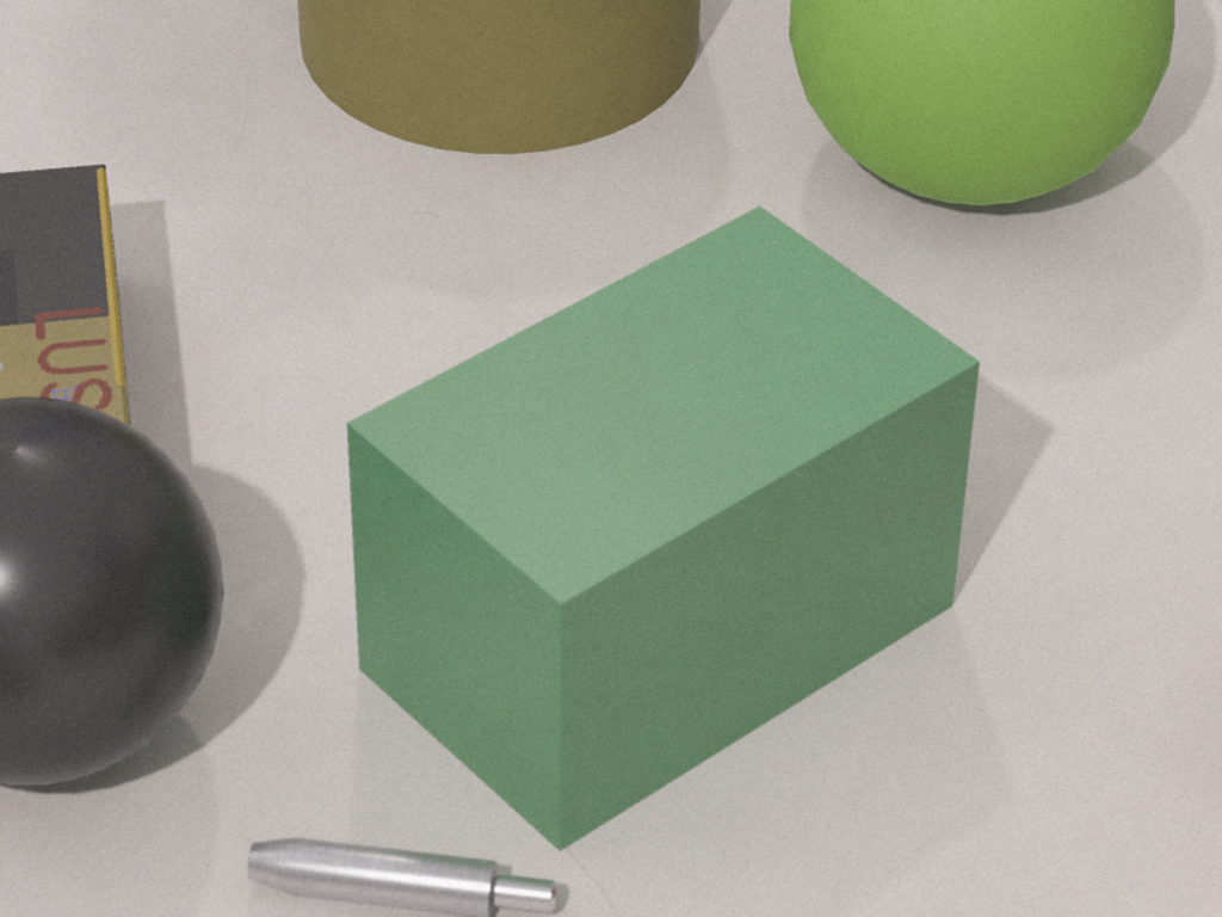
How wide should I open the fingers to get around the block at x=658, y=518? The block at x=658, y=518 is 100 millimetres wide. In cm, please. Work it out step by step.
Actual size ~ 10.0 cm, as given
No estimate is needed, so the answer is 10.0 cm.
